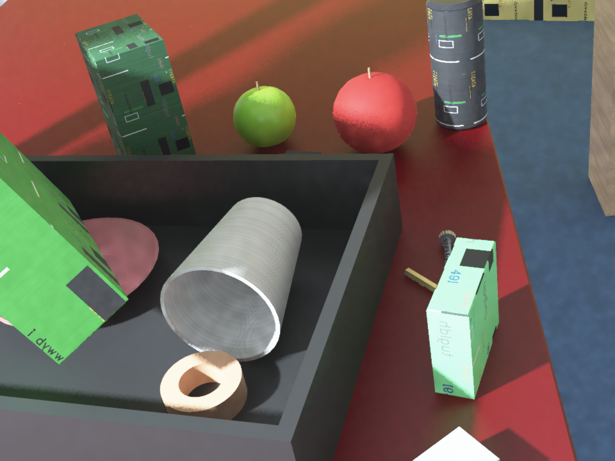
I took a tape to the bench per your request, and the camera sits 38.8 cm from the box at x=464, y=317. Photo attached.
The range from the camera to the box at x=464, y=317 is 38.8 cm.
